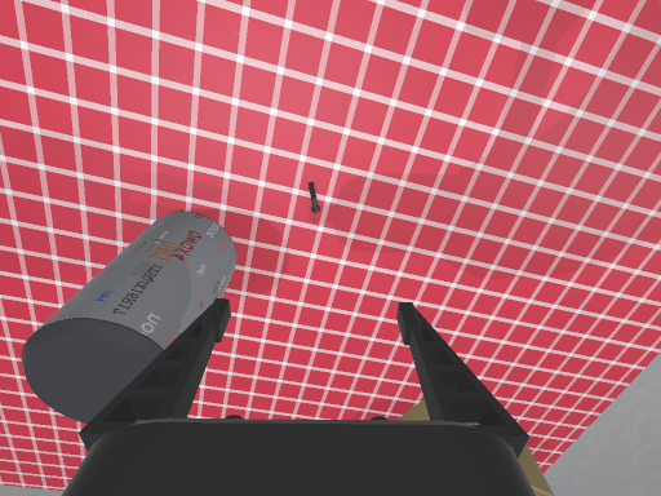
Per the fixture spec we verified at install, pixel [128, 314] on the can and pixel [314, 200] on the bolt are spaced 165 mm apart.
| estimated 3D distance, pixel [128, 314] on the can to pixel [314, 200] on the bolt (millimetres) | 165 |
